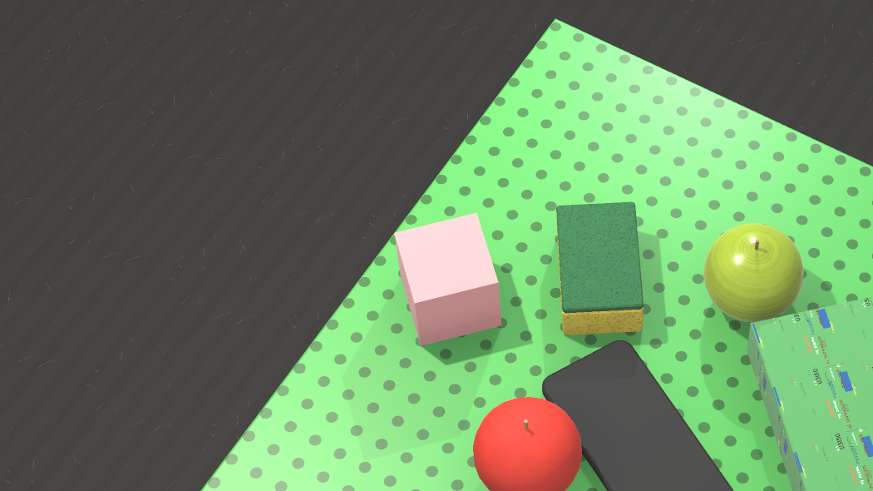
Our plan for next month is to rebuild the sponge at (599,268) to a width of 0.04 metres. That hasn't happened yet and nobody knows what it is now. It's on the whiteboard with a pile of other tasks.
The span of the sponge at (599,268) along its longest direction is 0.09 metres.
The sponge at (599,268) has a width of 0.06 metres.
